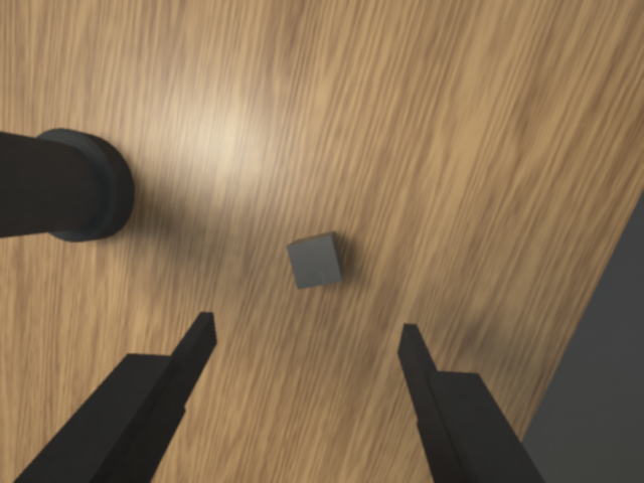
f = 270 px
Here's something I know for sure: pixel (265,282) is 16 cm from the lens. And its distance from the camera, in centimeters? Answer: 16 cm.
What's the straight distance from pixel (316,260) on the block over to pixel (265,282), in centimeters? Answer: 4.6 cm.
